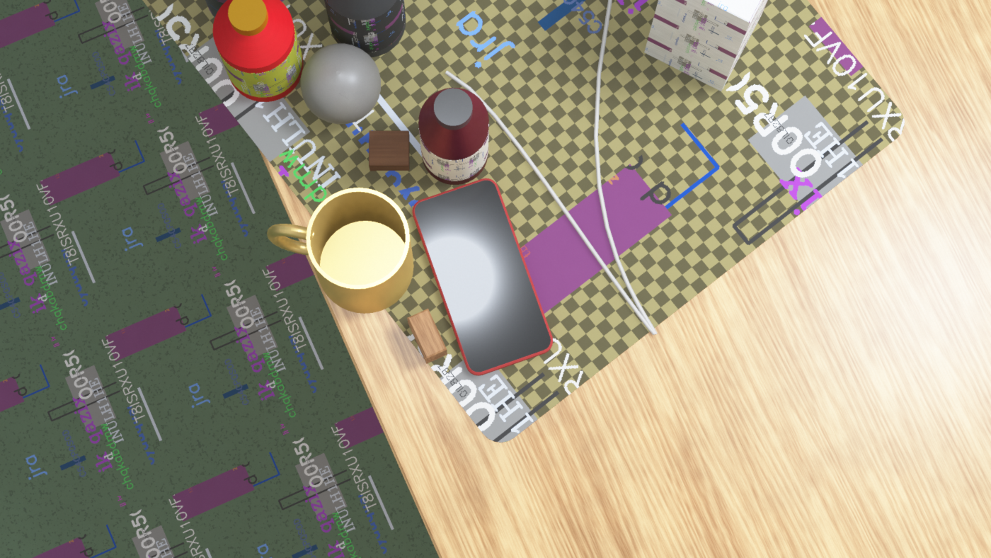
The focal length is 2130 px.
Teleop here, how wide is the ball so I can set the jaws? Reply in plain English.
0.07 meters, roughly.
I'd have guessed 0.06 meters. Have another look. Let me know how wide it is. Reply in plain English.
I'd say 0.07 meters.
